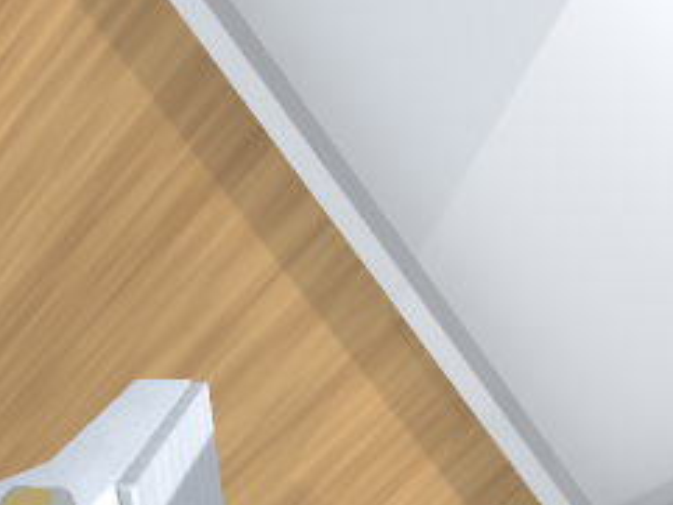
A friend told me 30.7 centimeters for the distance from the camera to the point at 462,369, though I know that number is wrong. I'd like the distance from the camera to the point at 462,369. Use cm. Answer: 23.8
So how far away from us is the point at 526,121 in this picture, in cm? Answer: 22.5
